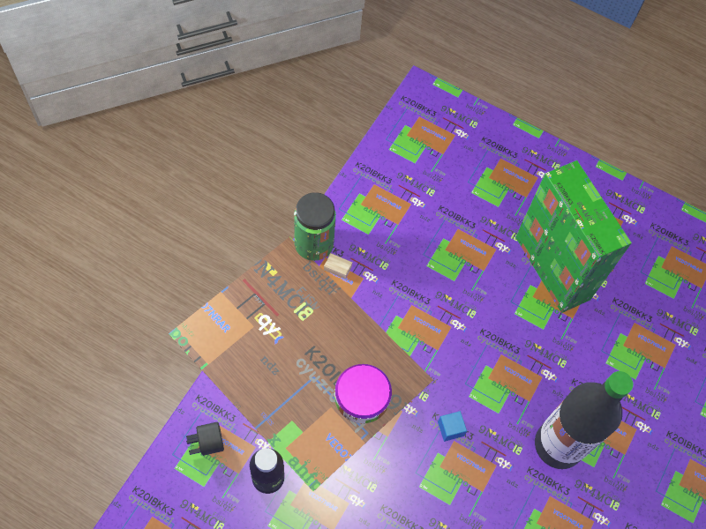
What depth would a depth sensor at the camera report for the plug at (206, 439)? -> I'd say 1.37 meters.
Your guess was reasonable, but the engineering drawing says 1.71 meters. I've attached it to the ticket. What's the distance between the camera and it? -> I'll go with the given 1.71 meters.
